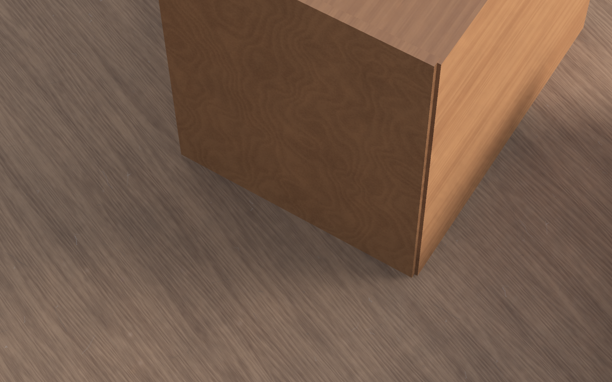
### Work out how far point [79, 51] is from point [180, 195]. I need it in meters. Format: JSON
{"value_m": 0.21}

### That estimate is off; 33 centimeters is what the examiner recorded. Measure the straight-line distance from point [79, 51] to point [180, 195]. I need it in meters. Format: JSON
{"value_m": 0.33}

